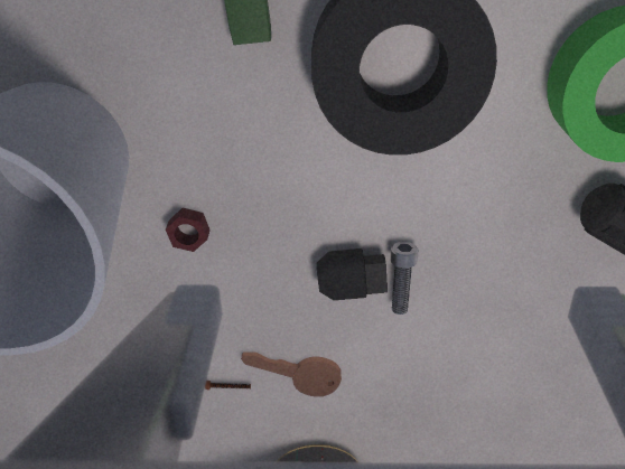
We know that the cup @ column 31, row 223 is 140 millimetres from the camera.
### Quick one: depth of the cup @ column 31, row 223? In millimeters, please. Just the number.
140

